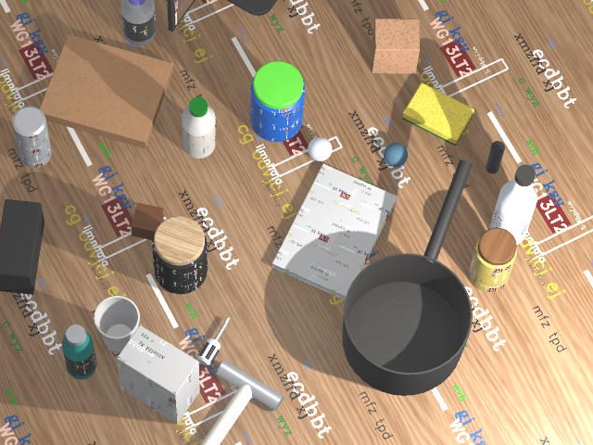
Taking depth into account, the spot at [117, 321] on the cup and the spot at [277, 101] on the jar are 43 cm apart.
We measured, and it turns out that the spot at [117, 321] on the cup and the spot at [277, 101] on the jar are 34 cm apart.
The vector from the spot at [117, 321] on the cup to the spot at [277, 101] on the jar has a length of 34 cm.
